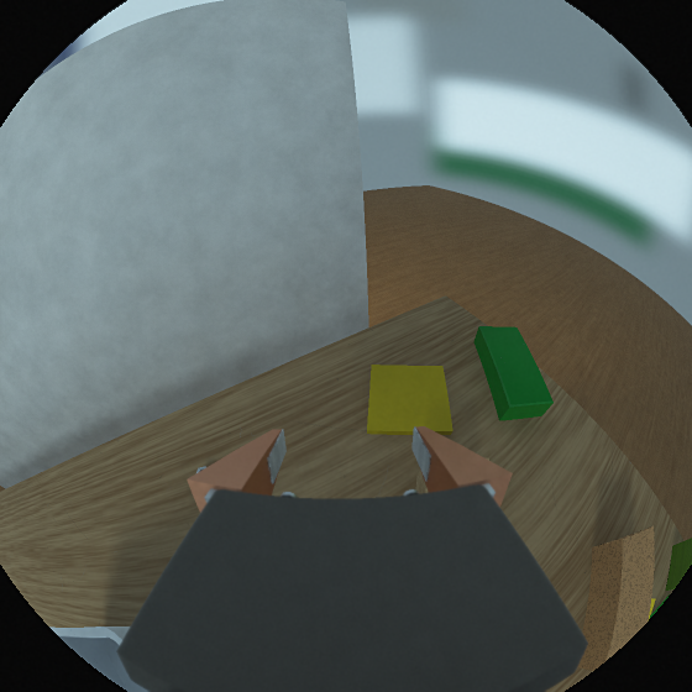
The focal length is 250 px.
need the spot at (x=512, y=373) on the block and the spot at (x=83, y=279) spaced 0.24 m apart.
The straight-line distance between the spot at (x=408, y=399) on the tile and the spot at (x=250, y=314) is 0.354 m.
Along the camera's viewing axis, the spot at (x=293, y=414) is 0.215 m out.
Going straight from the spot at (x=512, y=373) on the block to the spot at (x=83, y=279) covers 0.584 m.
